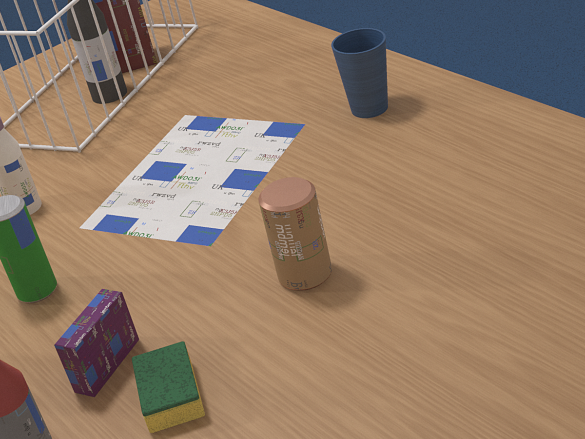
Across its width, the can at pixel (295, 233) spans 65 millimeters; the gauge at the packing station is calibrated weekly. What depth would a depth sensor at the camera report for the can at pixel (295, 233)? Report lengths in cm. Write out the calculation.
Physical span = 6.5 cm (your figure)
Opposite edges: (268, 239), (323, 227)
Span in the image = sqrt((323 - 268)**2 + (239 - 227)**2) = 56 px
Focal length ~ 1060 px
Distance from the camera = focal length * physical span / span in the image = 1060 * 6.5 / 56 = 123.0 cm
